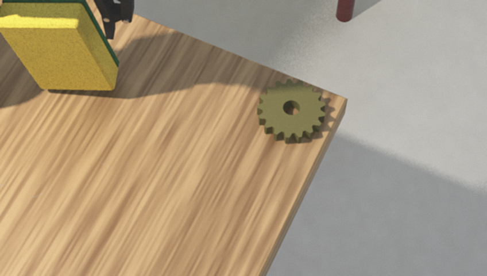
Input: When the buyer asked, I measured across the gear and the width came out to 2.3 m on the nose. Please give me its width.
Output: It looks closer to 2.3 inches, so I'd double-check that 2.3 m.
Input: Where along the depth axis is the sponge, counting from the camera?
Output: 31.6 inches
